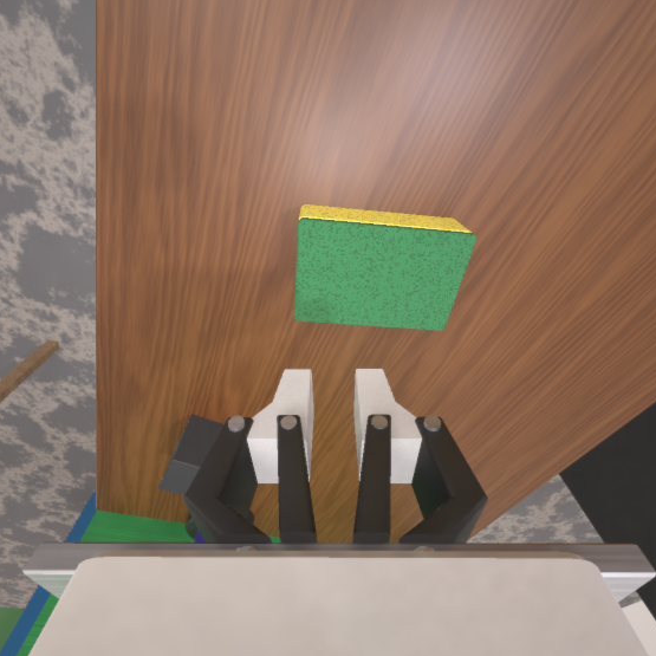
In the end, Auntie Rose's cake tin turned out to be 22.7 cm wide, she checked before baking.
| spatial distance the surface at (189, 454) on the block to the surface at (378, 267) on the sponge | 24.4 cm |
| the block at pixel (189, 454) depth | 30 cm |
